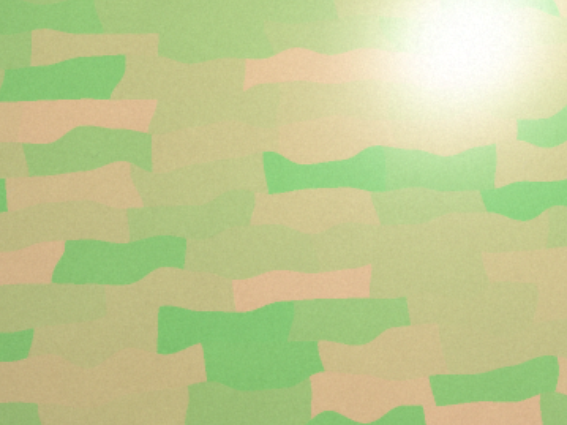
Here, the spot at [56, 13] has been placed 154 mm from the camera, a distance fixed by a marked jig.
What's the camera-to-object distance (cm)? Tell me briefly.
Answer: Based on your figure, 15.4 cm.
